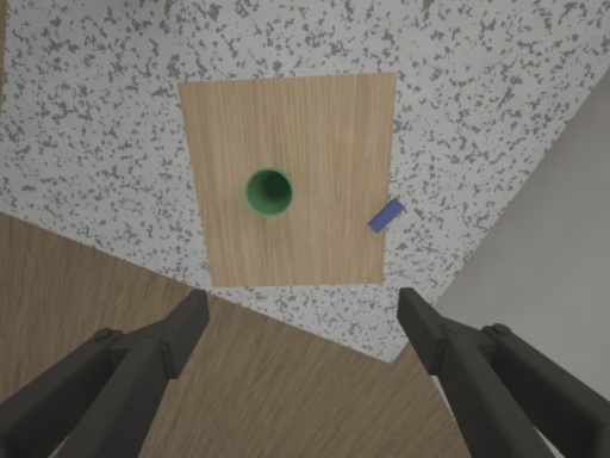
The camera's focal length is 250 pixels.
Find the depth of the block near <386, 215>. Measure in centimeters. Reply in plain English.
Around 43.1 centimetres.
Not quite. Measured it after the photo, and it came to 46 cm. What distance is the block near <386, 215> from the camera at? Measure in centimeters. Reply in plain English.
It's 46 centimetres.
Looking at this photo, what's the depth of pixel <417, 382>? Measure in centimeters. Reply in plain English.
Depth: 182.6 centimetres.
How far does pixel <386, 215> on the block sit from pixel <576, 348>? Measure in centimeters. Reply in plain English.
I get 36.2 centimetres.
